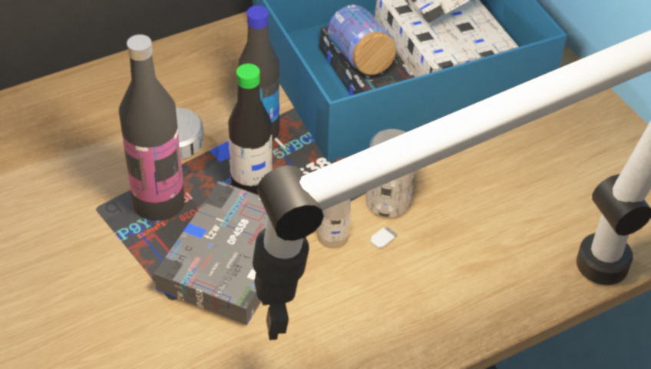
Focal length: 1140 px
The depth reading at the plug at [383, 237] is 5.3 ft.
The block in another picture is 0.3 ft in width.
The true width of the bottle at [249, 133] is 0.2 ft.
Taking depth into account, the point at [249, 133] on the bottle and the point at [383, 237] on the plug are 0.8 ft apart.
